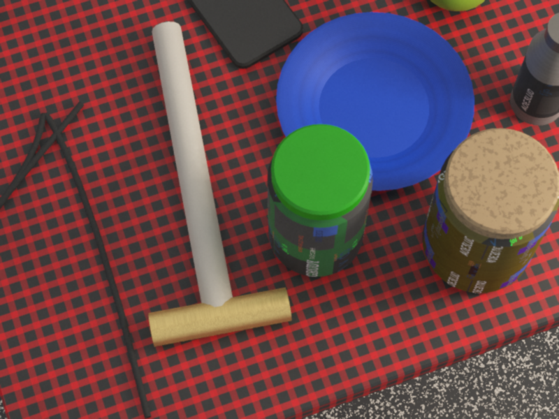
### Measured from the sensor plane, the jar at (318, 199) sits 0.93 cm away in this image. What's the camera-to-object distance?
I think there's been a mix-up: it looks like 0.93 m, not 0.93 cm.

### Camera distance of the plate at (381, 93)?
Approximately 1.11 m.

